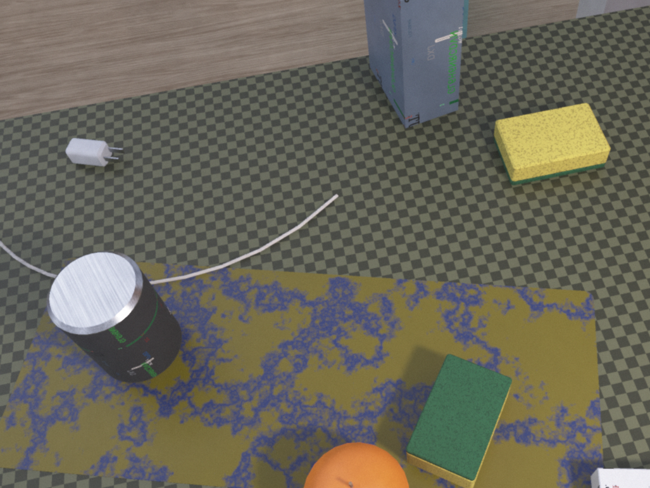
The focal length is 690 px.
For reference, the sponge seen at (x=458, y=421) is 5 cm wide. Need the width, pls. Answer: 5 cm
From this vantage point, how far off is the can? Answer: The depth is 45.1 cm.
